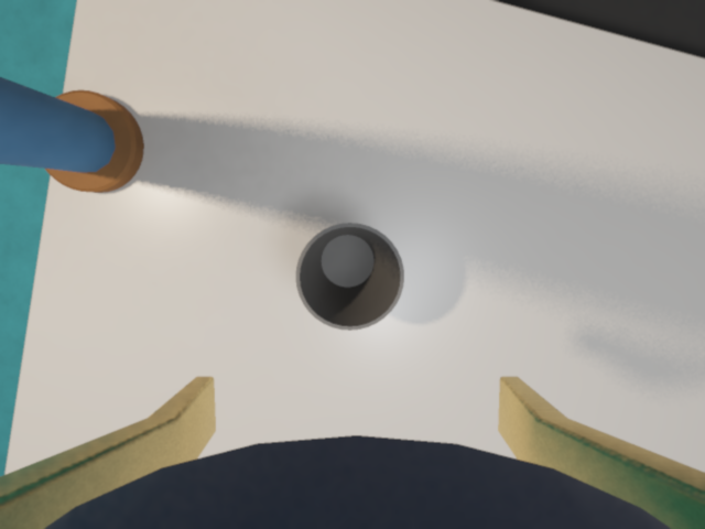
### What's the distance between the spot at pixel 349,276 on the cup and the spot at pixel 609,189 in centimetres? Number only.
27

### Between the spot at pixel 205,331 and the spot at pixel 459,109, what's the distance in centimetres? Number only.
32.9

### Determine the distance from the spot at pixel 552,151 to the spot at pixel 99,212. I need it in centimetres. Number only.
44.1

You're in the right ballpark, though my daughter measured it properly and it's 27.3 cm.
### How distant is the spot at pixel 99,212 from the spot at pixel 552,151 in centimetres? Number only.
27.3

